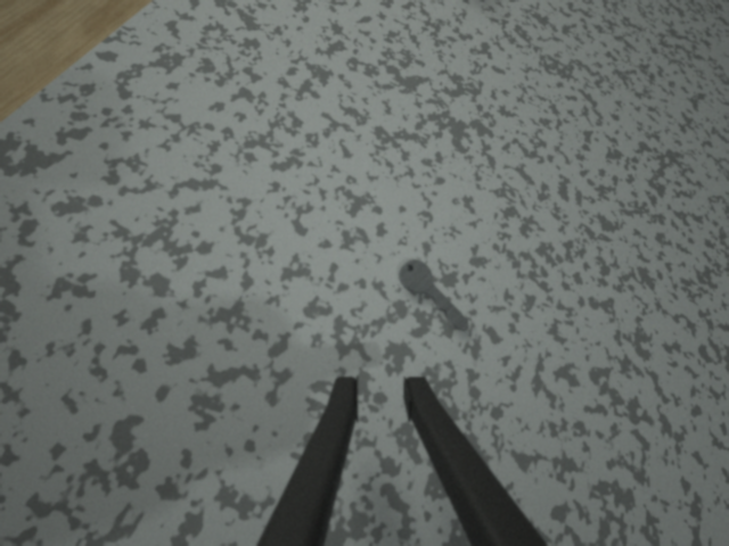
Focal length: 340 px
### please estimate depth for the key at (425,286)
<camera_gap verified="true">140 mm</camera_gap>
140 mm

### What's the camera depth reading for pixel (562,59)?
approx. 225 mm

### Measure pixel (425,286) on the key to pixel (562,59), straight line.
approx. 198 mm

